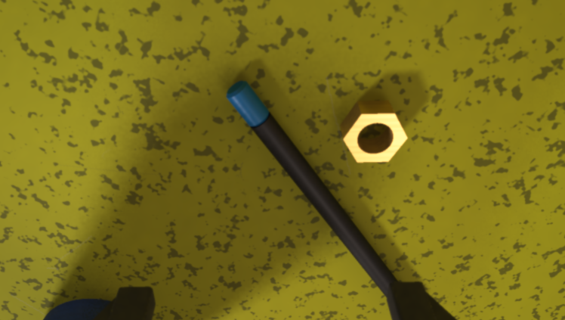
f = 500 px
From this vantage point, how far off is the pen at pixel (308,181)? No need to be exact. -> 18 centimeters
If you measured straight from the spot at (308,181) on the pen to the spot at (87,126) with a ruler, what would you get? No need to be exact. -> 8 centimeters
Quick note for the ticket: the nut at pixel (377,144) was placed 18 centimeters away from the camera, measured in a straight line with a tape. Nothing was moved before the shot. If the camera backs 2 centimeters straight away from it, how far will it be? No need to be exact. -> 20 centimeters
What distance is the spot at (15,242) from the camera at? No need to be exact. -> 21 centimeters
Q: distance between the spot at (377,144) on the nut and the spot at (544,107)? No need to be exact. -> 6 centimeters
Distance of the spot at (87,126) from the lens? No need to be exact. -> 18 centimeters
